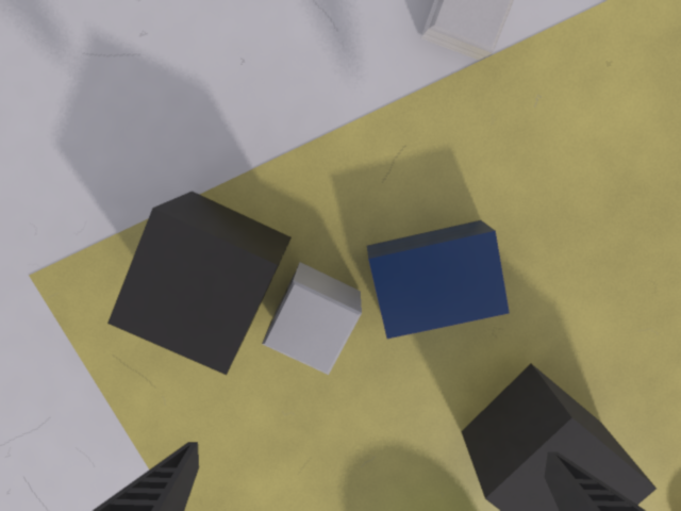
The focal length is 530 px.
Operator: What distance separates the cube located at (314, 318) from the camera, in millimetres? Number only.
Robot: 196
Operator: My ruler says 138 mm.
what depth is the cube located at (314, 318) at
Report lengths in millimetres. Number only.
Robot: 138
